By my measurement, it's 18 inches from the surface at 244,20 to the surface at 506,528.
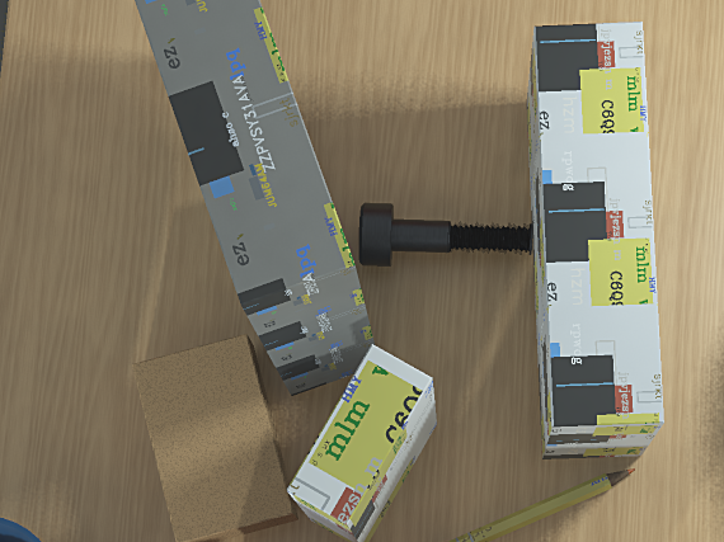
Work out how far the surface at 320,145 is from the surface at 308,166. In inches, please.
I get 14.5 inches.
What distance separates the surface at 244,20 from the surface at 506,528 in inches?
It comes to 18 inches.
